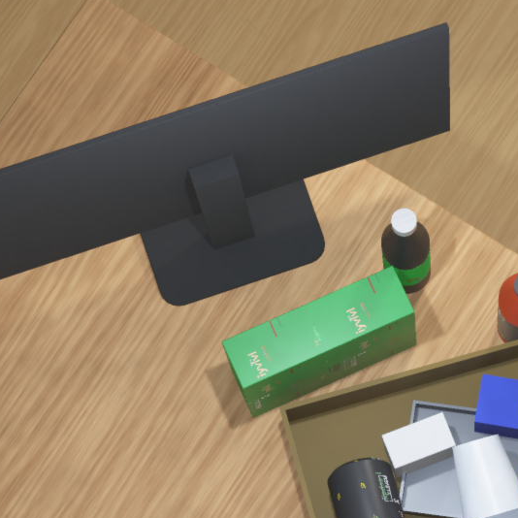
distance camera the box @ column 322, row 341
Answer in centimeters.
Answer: 336 cm.
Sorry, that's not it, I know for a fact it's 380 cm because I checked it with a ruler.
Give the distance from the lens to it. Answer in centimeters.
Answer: 380 cm.
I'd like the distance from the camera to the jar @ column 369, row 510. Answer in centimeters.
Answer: 383 cm.
